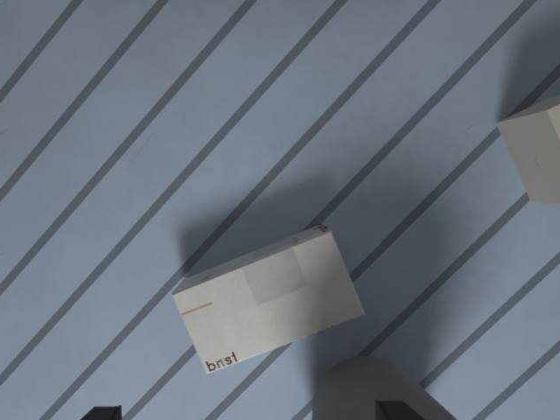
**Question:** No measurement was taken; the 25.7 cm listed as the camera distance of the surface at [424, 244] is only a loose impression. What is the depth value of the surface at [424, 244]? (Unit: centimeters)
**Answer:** 21.7 centimeters

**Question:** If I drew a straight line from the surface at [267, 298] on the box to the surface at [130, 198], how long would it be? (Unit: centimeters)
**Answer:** 9.9 centimeters

